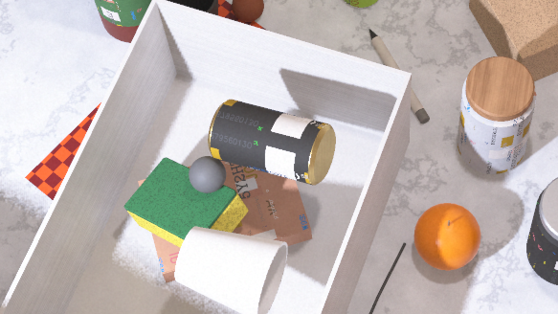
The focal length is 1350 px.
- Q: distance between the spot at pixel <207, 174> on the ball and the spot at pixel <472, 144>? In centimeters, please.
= 30
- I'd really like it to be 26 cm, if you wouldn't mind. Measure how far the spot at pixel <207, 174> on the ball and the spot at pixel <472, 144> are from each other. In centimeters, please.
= 30
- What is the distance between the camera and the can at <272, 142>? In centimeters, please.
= 140
